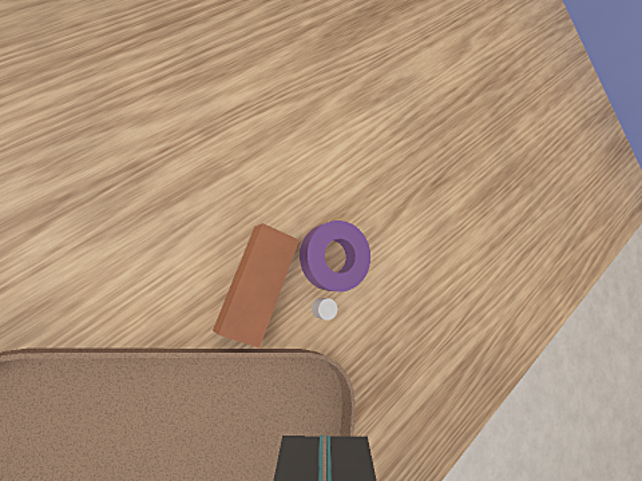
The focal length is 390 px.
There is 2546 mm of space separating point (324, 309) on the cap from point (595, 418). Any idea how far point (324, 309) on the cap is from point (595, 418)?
2546 mm
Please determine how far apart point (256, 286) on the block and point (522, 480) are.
about 2210 mm
